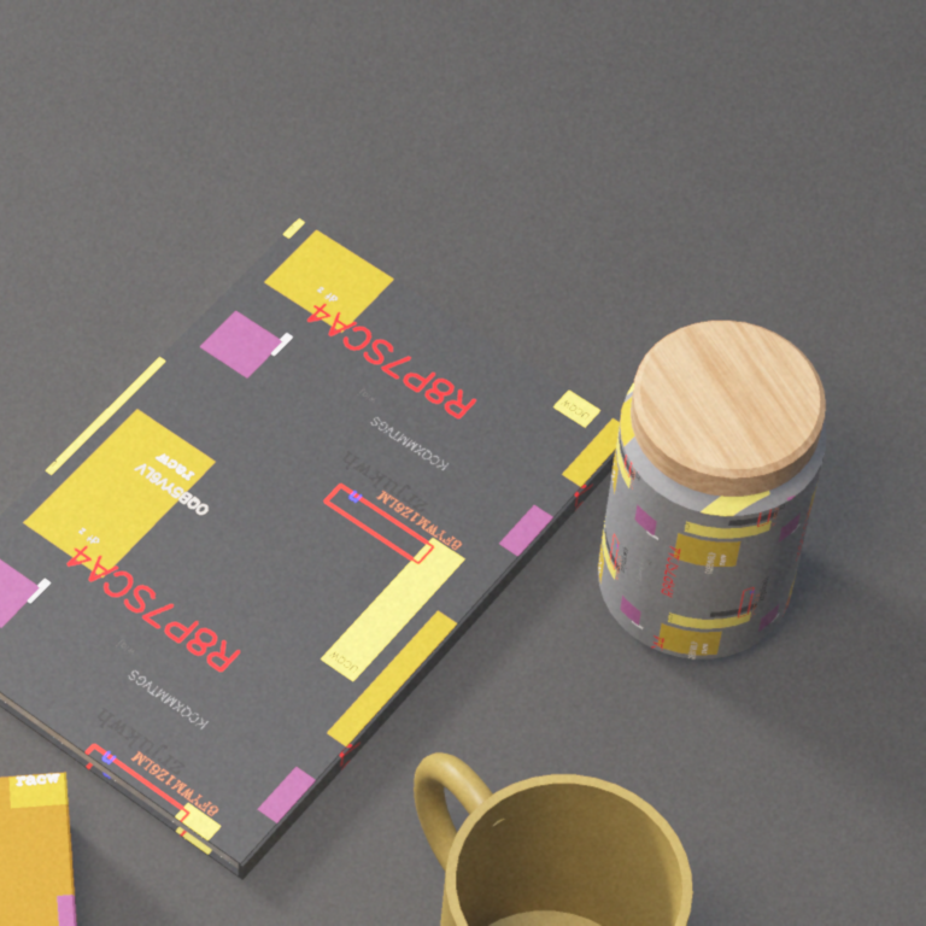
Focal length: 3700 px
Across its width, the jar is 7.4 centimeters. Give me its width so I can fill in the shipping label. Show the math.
Actual size = 7.4 cm (your figure)
Answer: 7.4 cm
